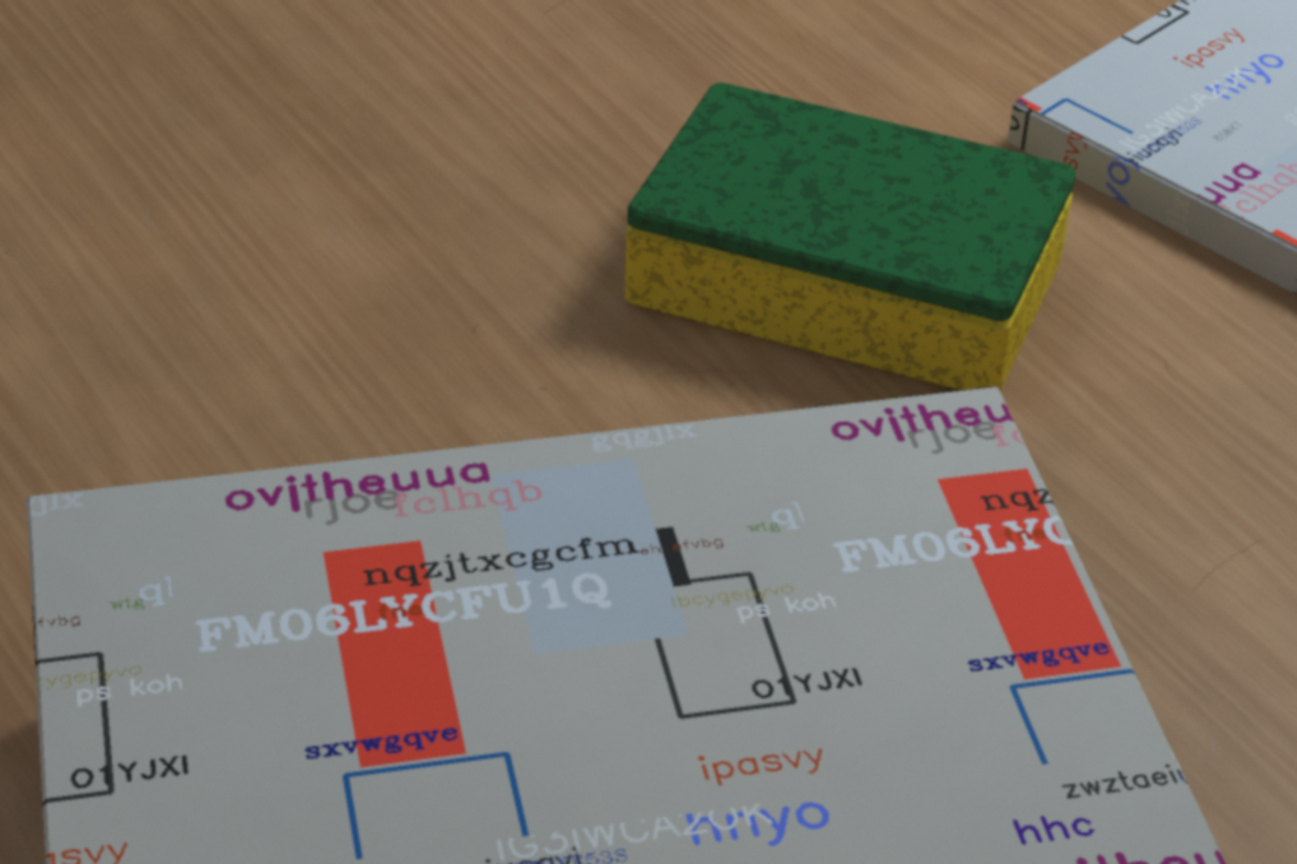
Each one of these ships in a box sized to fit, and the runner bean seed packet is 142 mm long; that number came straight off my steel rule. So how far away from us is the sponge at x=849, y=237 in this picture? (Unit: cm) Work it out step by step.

Real size ≈ 10.7 cm
Edge pixels: (640, 188), (1048, 285)
Apparent size = √((1048 − 640)² + (285 − 188)²) = 419 px
Focal length ≈ 2590 px
Distance = focal length × real size / apparent size = 2590 × 10.7 / 419 = 66.1 cm
